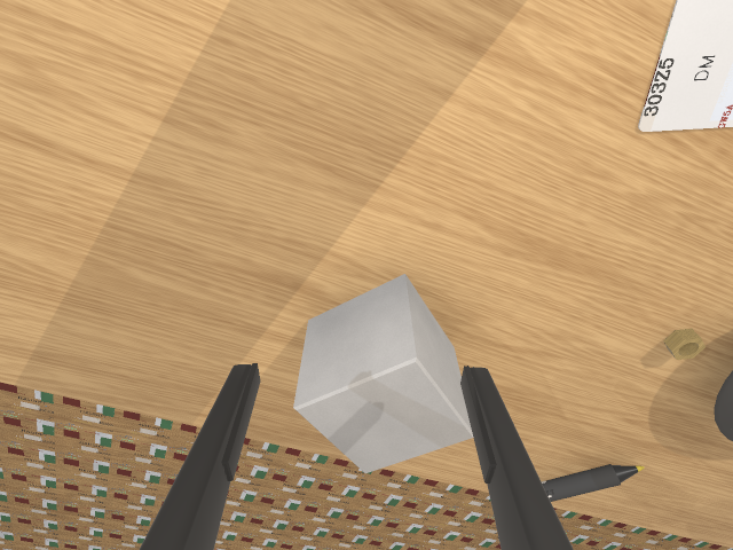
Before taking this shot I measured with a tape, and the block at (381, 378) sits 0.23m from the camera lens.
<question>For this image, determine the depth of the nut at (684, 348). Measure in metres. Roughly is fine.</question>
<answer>0.32m</answer>
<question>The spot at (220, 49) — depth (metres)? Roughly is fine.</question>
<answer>0.21m</answer>
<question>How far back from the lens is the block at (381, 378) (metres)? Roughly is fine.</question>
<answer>0.23m</answer>
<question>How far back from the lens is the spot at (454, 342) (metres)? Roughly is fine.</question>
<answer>0.33m</answer>
